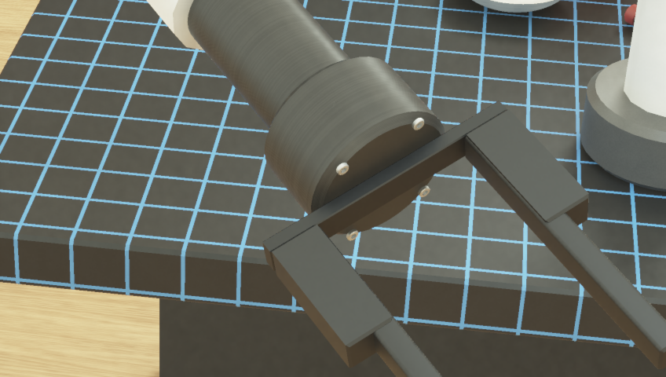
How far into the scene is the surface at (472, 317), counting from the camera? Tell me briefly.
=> 33.8 in or so.
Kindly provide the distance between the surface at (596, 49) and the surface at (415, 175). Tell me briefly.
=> Approximately 15.6 in.
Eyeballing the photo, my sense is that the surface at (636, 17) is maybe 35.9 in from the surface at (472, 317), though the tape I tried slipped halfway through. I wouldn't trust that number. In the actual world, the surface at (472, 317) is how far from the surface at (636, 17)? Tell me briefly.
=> My estimate is 7.2 in.
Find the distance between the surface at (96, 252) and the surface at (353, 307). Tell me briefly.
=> Close to 9.9 in.
